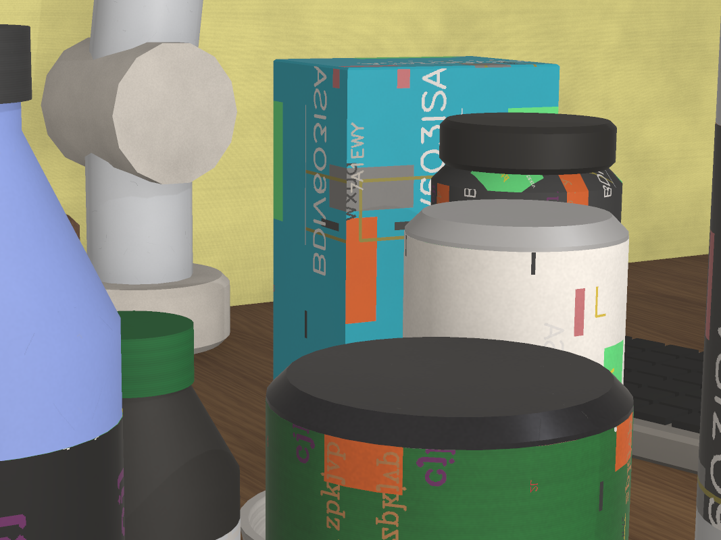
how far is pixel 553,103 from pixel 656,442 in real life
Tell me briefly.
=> Straight line: 139mm.
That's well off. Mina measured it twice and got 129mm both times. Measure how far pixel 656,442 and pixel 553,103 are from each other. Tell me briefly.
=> 129mm, going by the figure you gave.
